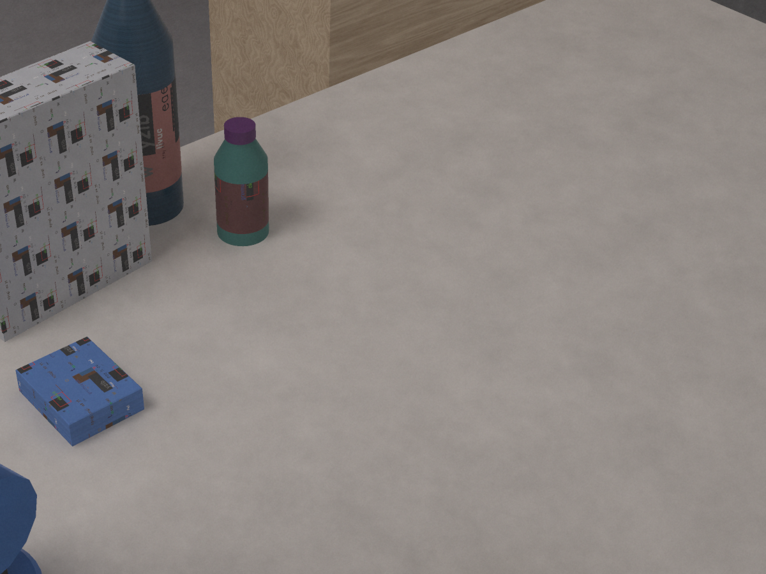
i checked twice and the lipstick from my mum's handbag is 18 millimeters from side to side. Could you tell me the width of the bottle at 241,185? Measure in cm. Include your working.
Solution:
Depth ≈ 122.3 cm
Endpoints: (215, 182), (268, 180)
Apparent size = √((268 - 215)² + (182 - 180)²) = 53 px
Focal length ≈ 1270 px
Actual size = depth × apparent size / focal length = 122.3 × 53 / 1270 = 5.1 cm
